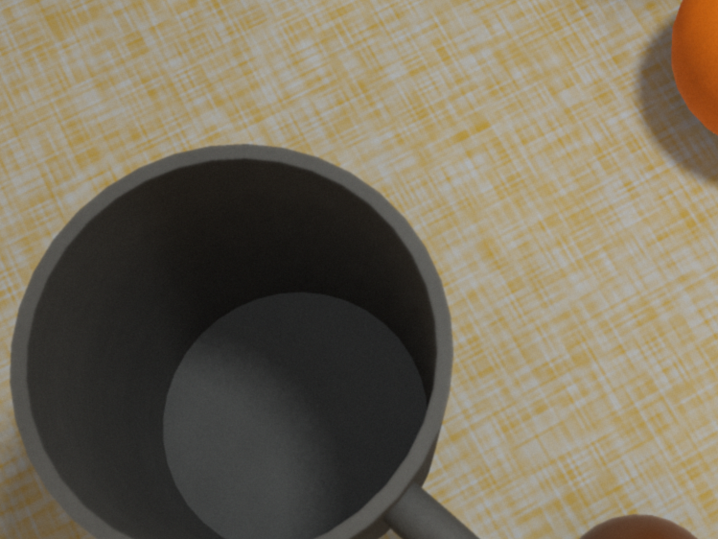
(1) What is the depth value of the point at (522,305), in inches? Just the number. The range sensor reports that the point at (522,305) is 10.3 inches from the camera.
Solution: 10.3
